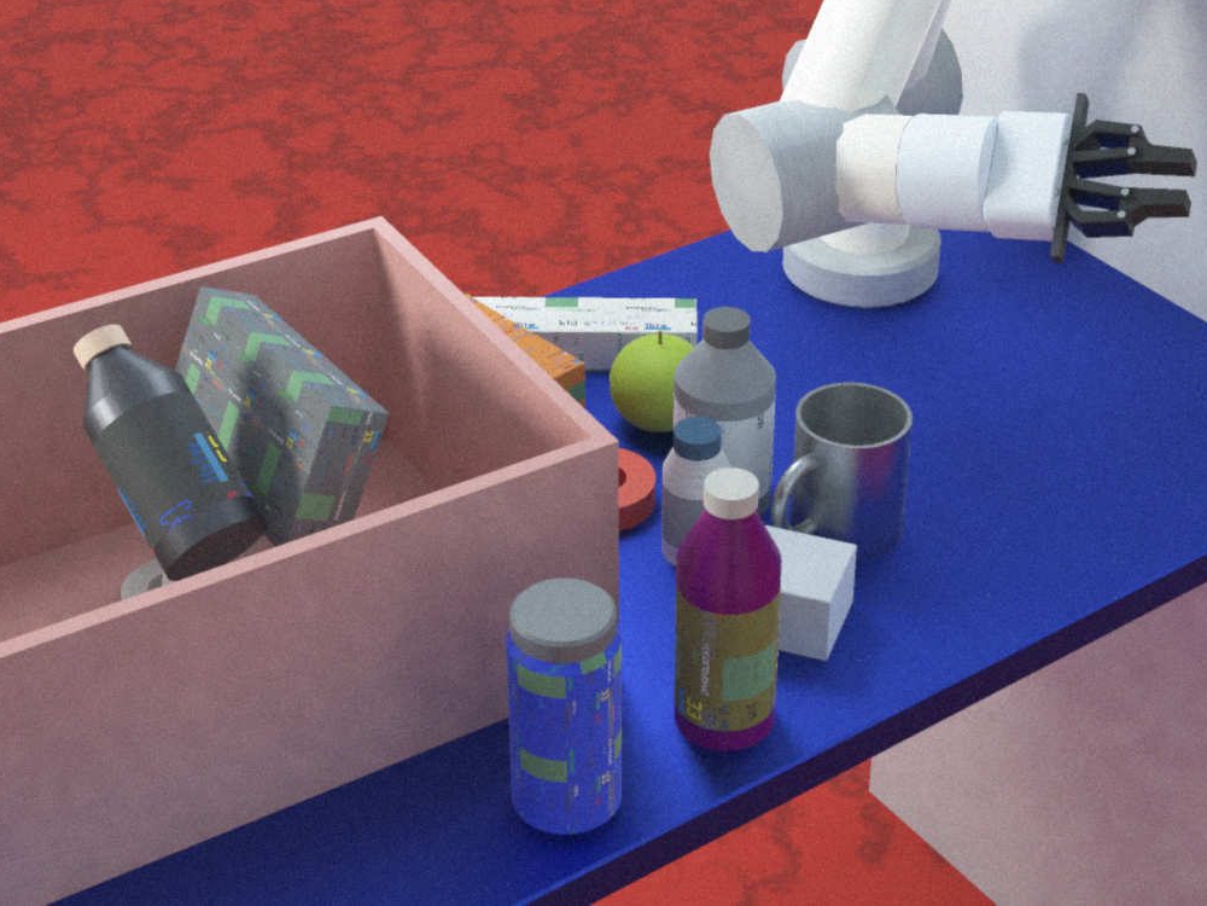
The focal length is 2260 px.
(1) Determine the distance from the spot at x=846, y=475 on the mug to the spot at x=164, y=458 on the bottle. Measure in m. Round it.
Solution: 0.43 m
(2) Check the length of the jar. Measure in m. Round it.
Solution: 0.14 m
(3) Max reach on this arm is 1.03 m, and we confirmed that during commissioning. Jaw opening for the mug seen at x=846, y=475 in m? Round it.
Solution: 0.08 m
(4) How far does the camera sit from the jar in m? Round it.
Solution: 1.19 m
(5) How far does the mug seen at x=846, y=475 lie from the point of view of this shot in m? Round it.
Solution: 1.42 m
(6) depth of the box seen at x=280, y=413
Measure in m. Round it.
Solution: 1.29 m
